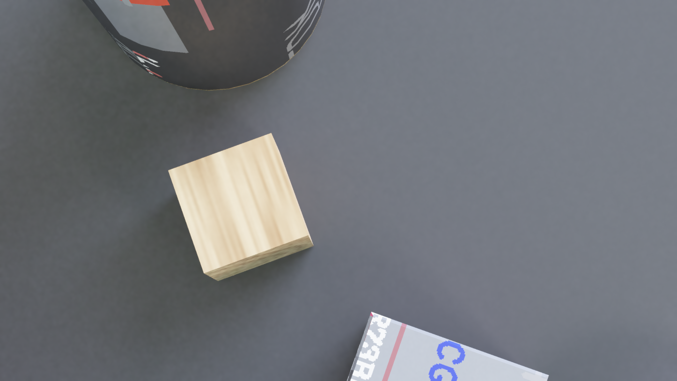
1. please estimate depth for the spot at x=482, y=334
337 mm.
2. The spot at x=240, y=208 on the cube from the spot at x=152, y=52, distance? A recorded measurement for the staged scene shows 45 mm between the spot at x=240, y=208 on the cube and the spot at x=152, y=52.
45 mm.
